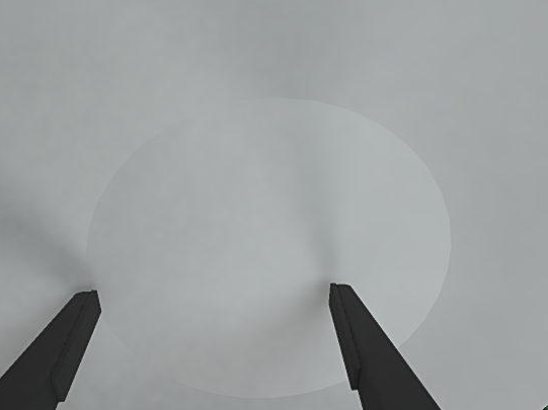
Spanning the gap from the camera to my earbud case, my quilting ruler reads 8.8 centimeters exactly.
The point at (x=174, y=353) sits 15.5 centimeters from the camera.
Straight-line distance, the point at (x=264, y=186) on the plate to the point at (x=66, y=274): 6.7 centimeters.
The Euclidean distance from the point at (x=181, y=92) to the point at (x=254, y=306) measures 7.5 centimeters.
